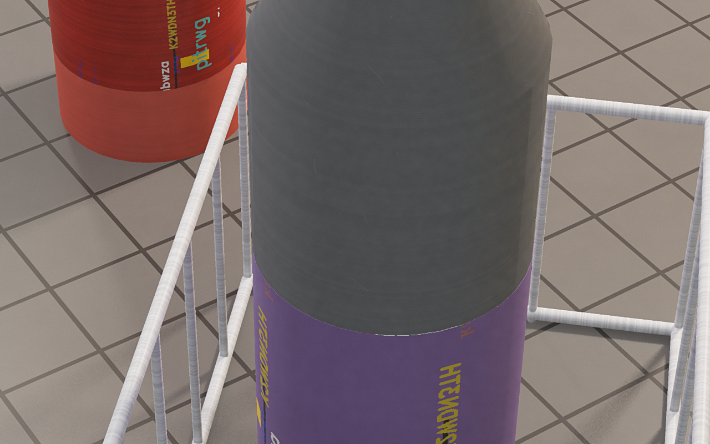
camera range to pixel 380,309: 57.4 centimeters
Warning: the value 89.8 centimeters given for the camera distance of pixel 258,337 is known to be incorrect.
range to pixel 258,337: 62.4 centimeters
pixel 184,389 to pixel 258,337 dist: 16.2 centimeters
